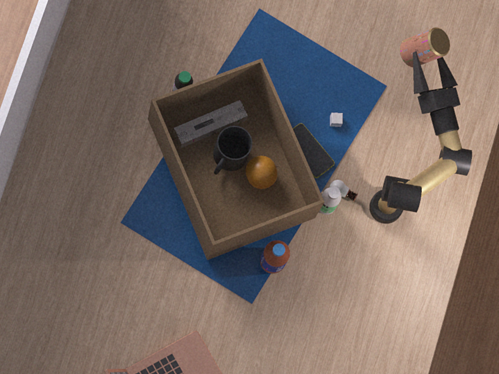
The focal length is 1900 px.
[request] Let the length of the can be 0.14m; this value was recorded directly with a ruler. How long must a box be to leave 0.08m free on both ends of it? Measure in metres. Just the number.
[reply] 0.3
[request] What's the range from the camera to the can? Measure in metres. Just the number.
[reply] 5.18
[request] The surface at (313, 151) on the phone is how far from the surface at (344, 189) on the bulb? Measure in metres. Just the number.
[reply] 0.15
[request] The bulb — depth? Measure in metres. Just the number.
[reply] 5.42
